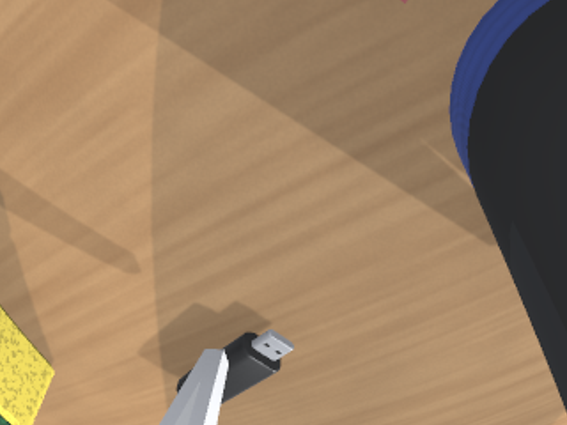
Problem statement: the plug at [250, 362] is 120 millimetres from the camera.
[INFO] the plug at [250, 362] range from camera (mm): 120
